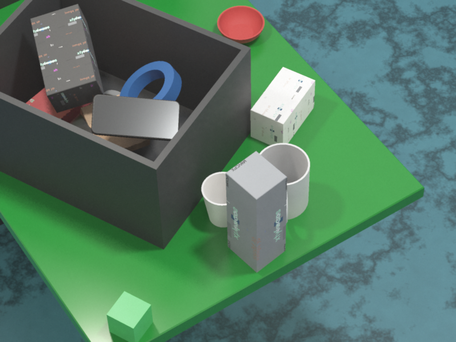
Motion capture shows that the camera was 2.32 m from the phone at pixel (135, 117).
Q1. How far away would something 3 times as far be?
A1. 6.96 m.

